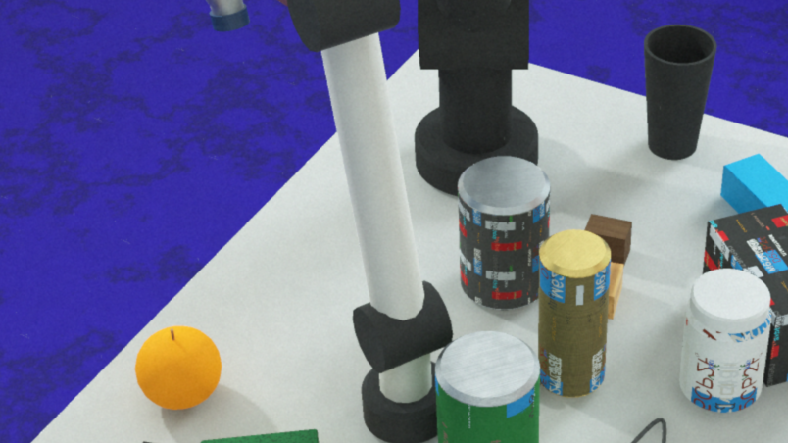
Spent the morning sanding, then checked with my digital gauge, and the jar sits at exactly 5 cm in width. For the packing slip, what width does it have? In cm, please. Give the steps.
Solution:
Actual span: about 5.0 cm, as given
So the width is 5.0 cm.
